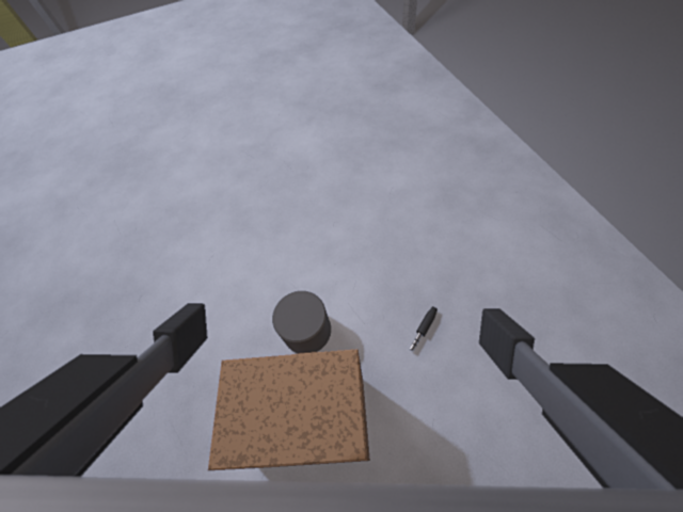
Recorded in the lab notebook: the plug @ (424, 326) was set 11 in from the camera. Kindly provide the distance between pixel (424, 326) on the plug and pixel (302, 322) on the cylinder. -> 3.9 in
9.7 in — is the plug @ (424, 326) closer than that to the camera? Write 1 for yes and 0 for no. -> 0
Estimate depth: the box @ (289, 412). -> 7.2 in
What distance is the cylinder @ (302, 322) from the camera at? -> 10.2 in
